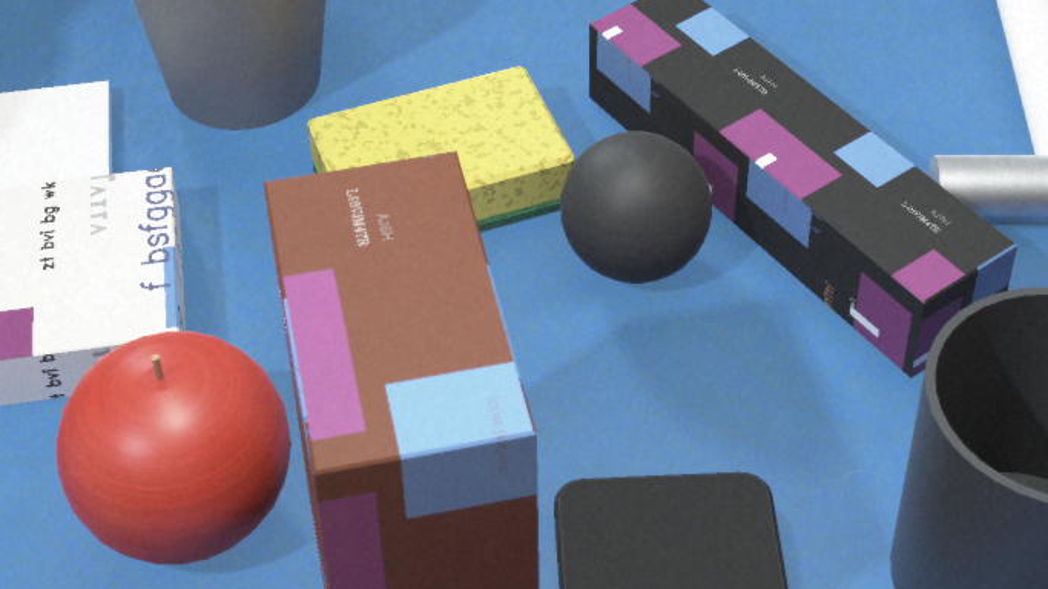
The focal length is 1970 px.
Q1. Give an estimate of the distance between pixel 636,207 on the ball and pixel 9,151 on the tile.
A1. approx. 10 inches

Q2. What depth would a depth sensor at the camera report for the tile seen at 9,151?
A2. approx. 31 inches

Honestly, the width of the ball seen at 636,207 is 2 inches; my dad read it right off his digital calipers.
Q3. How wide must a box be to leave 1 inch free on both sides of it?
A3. 4 inches

